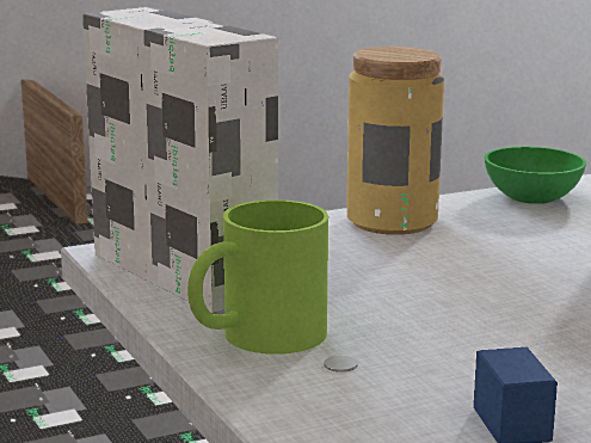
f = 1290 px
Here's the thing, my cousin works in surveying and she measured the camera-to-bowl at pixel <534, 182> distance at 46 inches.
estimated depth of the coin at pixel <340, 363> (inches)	33.6
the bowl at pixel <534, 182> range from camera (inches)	46
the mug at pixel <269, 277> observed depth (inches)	33.7
